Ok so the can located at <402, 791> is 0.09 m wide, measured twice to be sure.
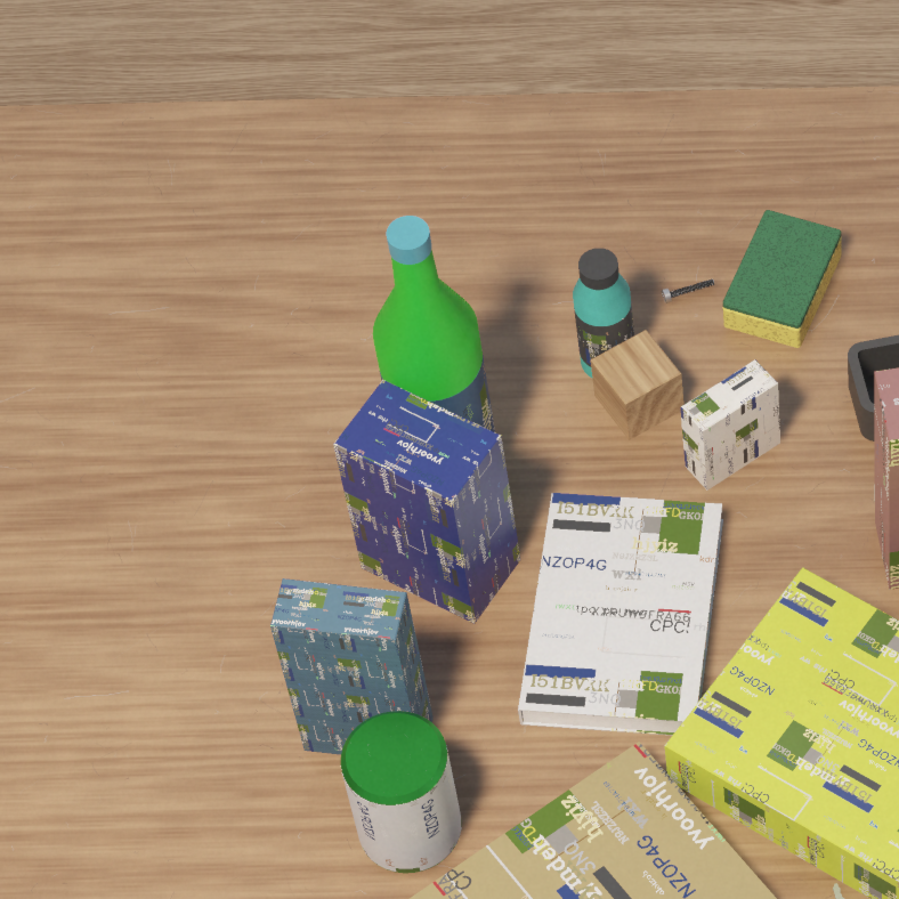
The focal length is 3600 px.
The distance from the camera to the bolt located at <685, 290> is 3.5 m.
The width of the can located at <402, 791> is 0.09 m.
